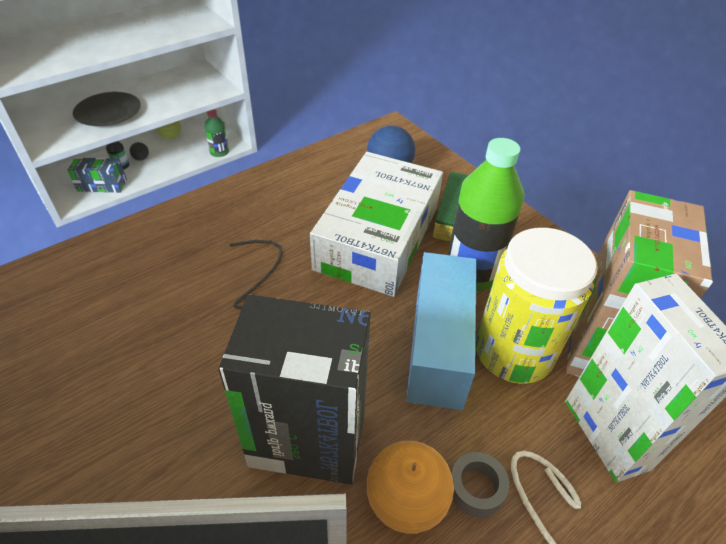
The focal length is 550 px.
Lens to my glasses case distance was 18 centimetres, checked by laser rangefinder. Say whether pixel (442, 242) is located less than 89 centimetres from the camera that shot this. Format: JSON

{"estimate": true}

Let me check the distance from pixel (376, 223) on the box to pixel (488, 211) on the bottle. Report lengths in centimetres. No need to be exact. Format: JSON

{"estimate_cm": 13}

